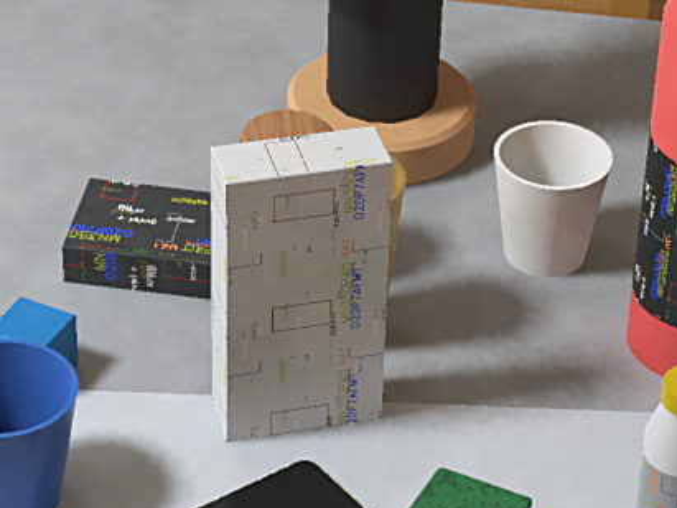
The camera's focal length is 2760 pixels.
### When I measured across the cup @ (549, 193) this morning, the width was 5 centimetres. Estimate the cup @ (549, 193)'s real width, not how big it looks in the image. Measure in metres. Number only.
0.05

